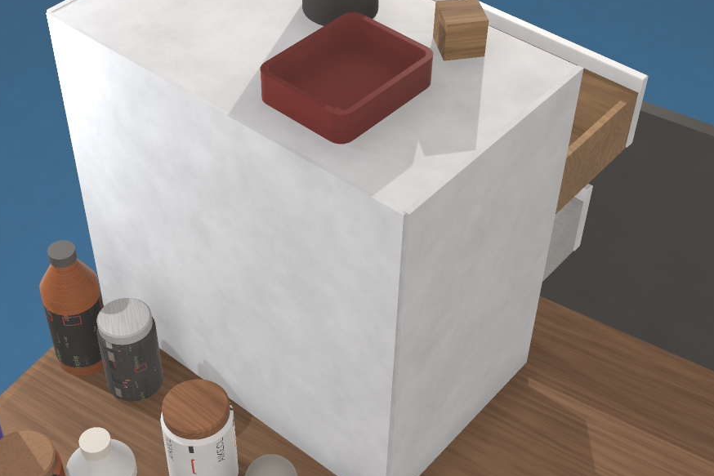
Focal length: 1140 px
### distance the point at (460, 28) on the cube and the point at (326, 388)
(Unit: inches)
They're about 15.1in apart.

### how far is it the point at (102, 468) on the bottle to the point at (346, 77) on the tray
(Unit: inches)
roughly 17.5in

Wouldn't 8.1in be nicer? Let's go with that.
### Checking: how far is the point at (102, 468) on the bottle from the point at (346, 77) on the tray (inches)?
approx 17.5in

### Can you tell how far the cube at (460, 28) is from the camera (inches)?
Roughly 41.5in.

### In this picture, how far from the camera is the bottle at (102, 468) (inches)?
It's roughly 43.4in from the lens.

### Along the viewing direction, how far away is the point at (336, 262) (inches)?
The camera is 40.2in from the point at (336, 262).

